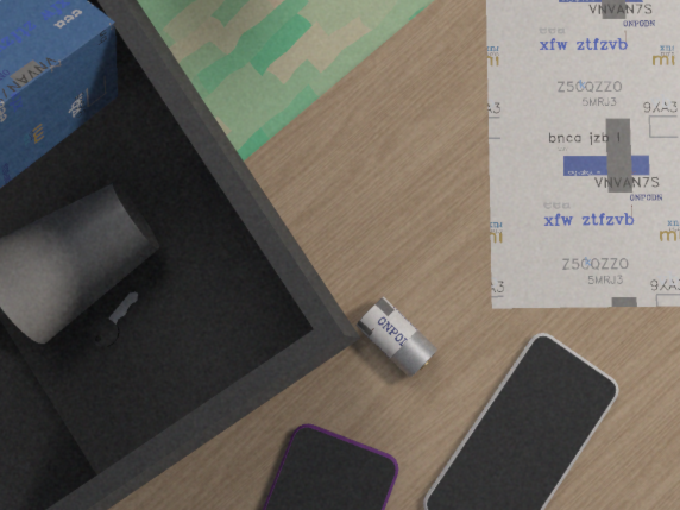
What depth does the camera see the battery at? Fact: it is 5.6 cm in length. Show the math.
Actual span: about 5.6 cm, as given
Edges: (369, 310), (425, 365)
Span in pixels = sqrt((425 - 369)^2 + (365 - 310)^2) = 78 px
Focal length: about 1090 px
Distance from the camera = focal length * actual span / span in pixels = 1090 * 5.6 / 78 = 78.3 cm
